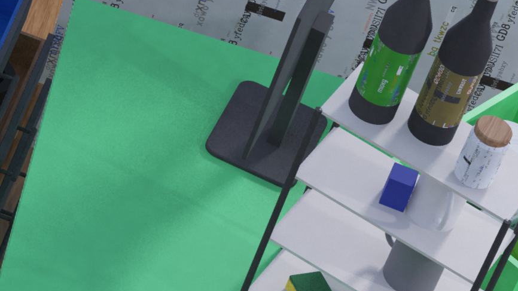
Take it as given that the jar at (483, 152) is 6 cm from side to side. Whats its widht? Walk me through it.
Actual span ≈ 6.0 cm (from the question)
Answer: 6.0 cm
